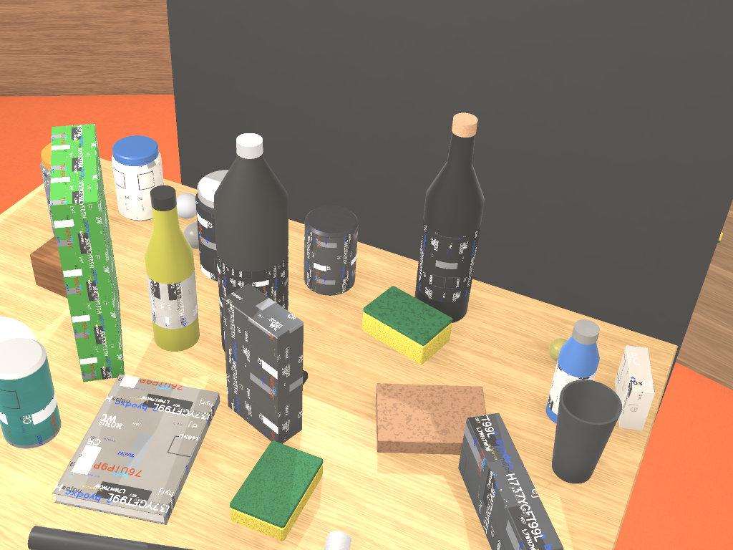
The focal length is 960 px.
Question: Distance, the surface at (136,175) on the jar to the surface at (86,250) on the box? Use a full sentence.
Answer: Between the surface at (136,175) on the jar and the surface at (86,250) on the box, the distance is 0.356m.

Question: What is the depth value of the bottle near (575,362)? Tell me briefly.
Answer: The depth of the bottle near (575,362) is 1.13m.

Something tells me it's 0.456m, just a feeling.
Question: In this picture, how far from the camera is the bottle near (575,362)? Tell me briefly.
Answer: The depth of the bottle near (575,362) is 1.13m.

